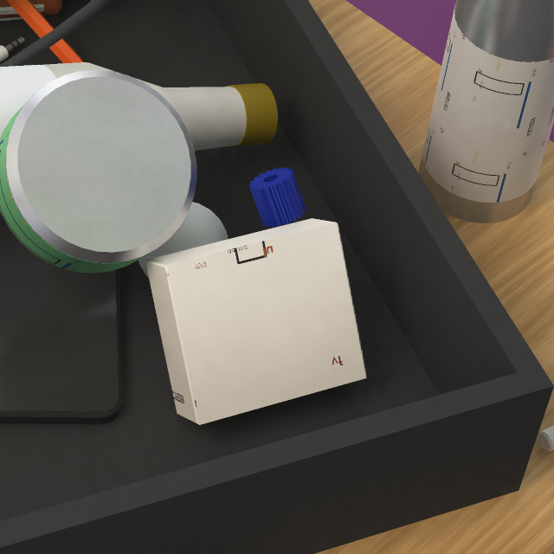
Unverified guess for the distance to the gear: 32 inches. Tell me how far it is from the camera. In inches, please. 34.4 inches
